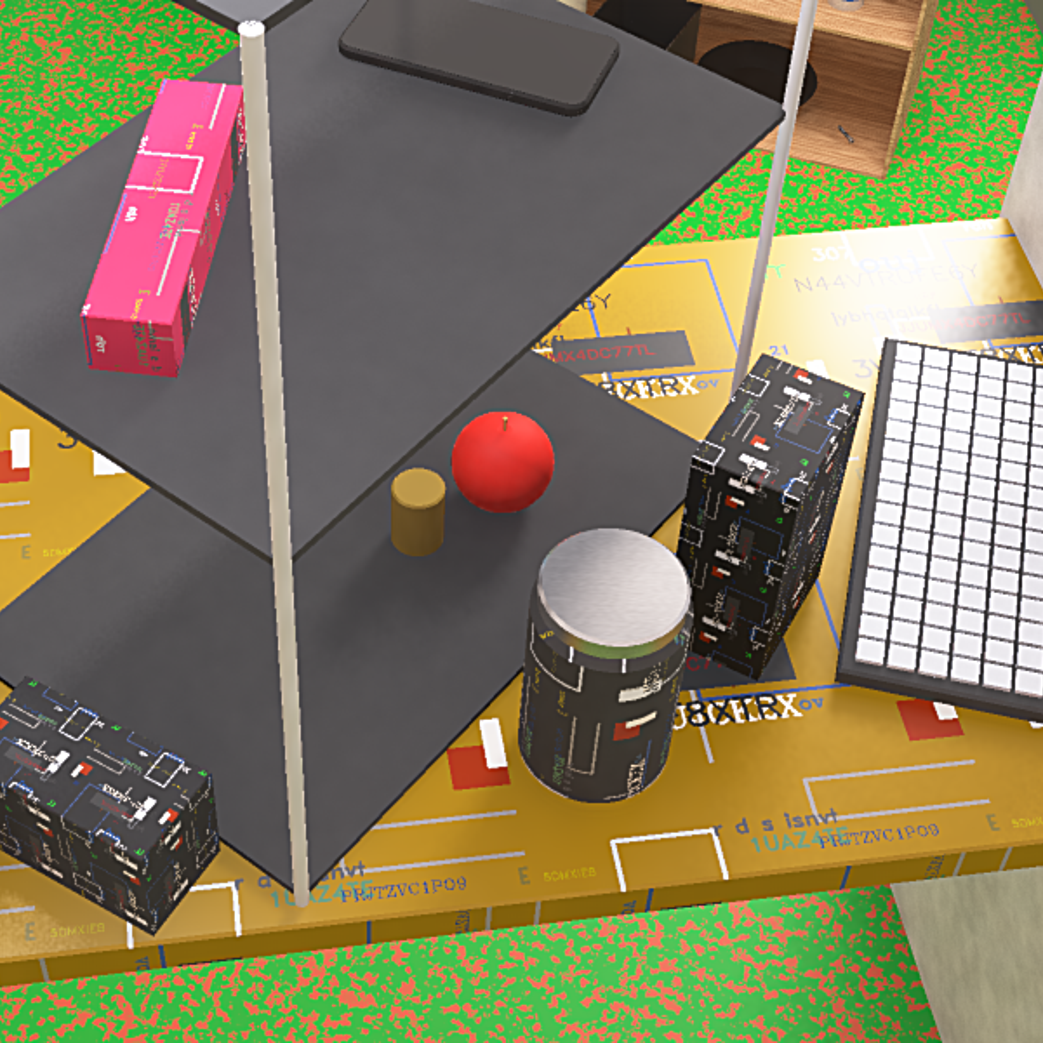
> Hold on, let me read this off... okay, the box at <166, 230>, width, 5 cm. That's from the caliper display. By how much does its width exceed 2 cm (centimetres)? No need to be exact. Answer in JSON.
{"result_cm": 3}
